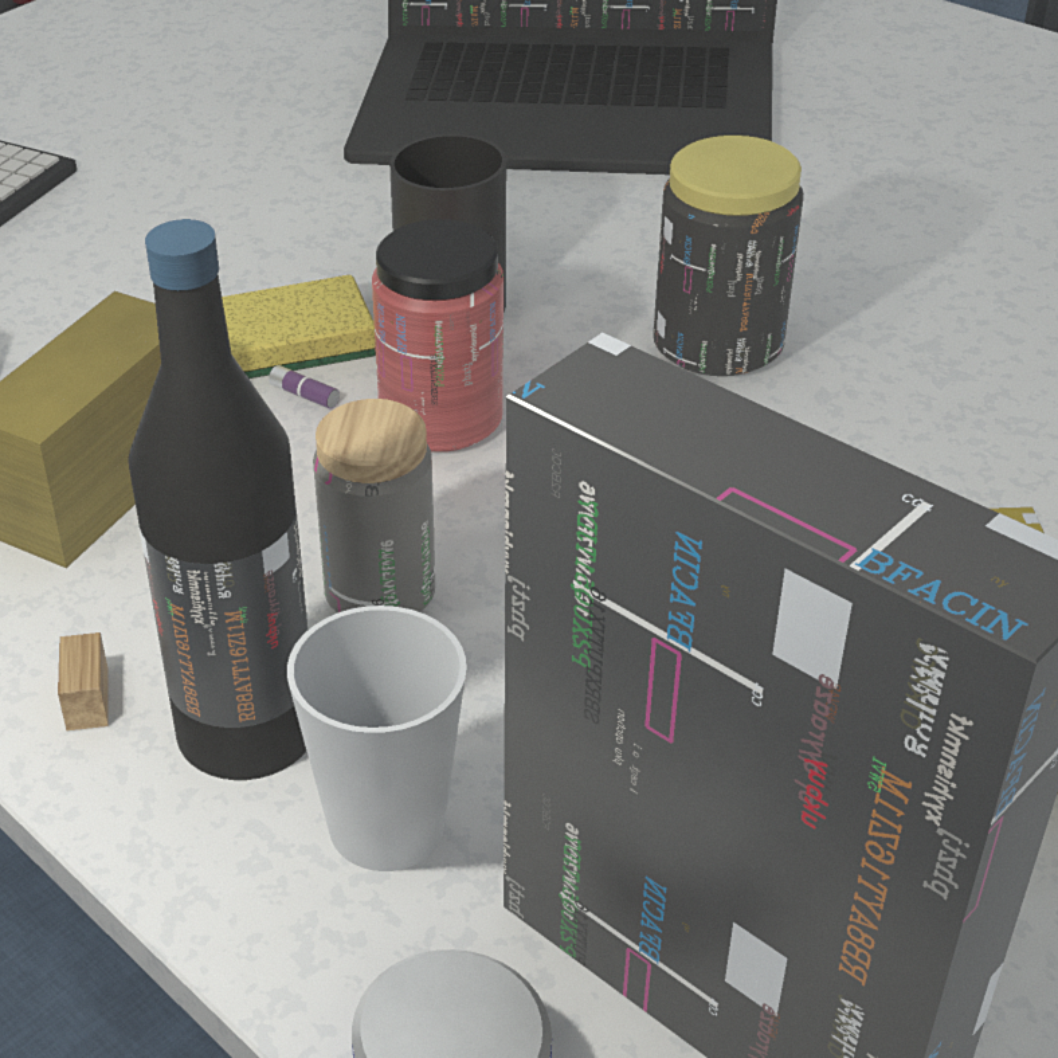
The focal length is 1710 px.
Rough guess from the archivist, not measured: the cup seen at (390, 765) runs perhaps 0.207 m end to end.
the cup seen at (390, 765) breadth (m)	0.072
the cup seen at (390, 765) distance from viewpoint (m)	0.772
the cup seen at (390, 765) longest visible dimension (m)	0.127
